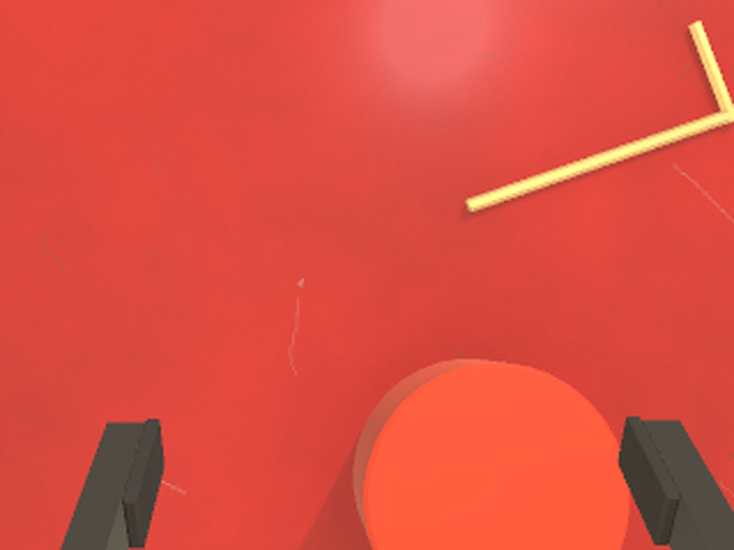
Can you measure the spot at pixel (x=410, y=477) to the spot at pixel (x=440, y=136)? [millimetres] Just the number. 79
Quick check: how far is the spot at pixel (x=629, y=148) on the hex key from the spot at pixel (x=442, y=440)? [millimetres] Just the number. 84
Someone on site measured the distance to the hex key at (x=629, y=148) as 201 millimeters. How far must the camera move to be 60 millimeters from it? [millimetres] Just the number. 141
